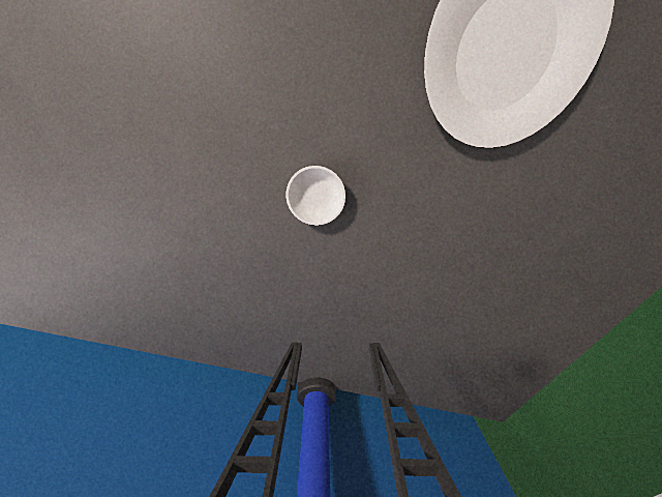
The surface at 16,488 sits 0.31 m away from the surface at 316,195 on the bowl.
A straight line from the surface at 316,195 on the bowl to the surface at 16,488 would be 0.31 m long.
